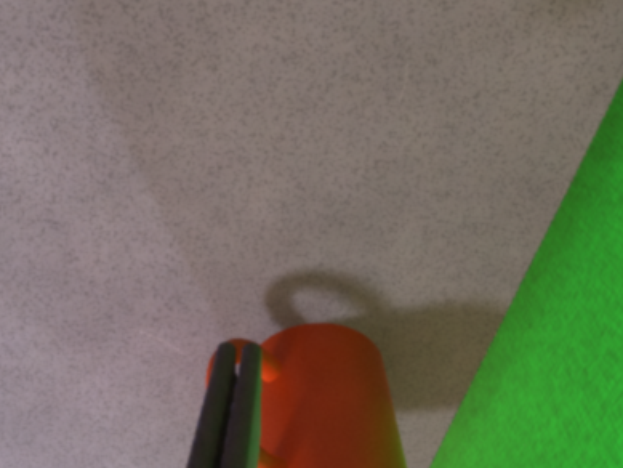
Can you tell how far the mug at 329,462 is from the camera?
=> 232 mm
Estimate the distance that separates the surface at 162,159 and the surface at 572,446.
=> 703 mm
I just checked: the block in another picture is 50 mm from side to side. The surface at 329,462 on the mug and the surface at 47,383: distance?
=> 145 mm
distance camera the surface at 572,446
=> 775 mm
